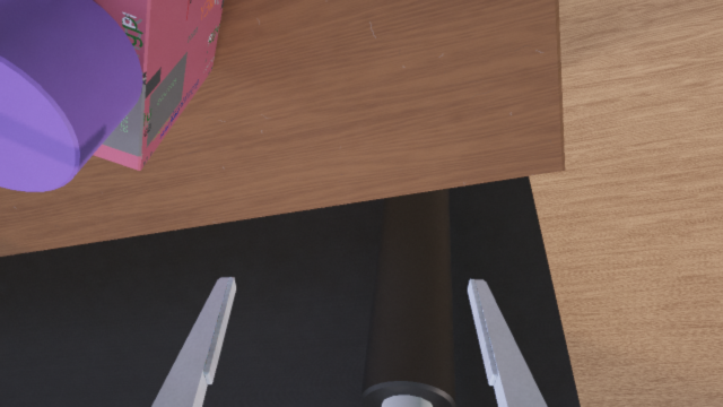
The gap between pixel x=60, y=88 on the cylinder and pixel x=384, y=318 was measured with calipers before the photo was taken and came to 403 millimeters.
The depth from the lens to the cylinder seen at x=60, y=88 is 127 millimeters.
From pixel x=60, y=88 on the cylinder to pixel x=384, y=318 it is 403 millimeters.
